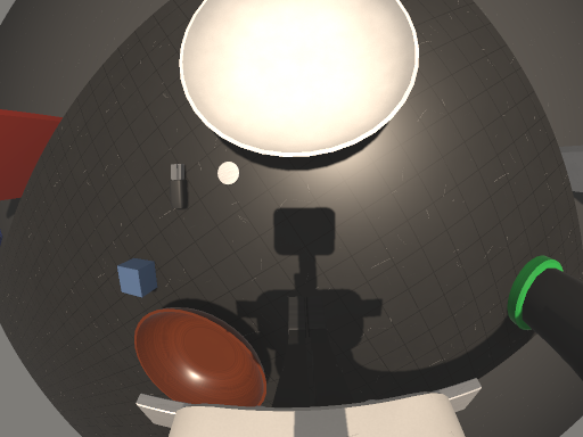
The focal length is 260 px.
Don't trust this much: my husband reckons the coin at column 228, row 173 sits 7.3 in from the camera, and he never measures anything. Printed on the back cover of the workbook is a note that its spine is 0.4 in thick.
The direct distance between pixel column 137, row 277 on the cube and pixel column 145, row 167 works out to 4.4 in.
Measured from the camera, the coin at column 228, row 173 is 8.9 in away.
